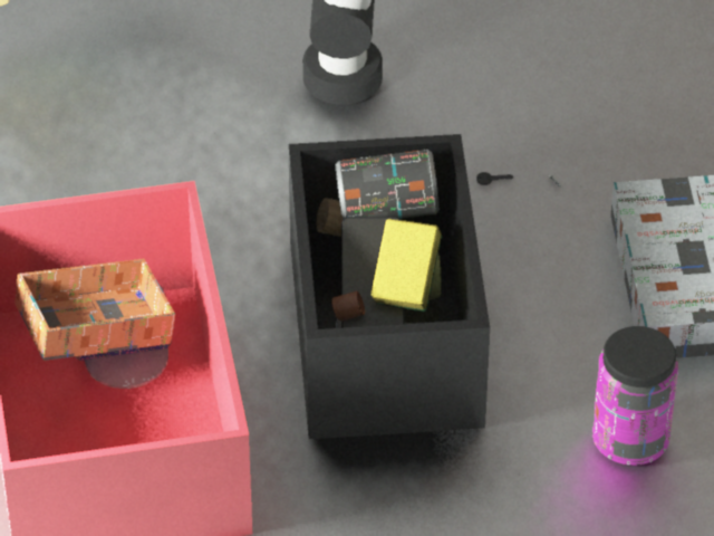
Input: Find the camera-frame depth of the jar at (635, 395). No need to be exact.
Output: roughly 3.3 m
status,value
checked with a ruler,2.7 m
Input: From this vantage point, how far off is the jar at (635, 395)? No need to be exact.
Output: 2.7 m
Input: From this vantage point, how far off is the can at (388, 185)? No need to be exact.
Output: roughly 2.8 m
